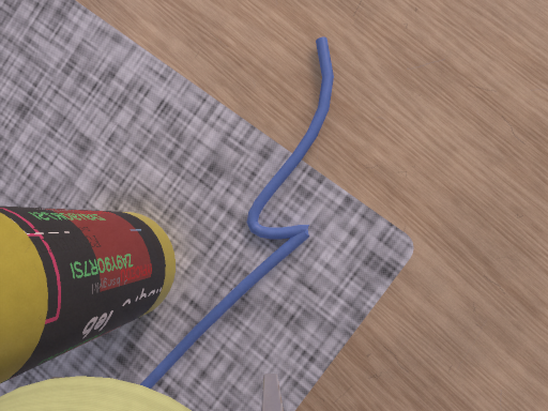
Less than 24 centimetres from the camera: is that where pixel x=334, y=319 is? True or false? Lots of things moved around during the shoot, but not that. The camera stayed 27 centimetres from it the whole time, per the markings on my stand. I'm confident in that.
false
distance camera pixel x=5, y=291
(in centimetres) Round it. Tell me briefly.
It's 14 centimetres away.
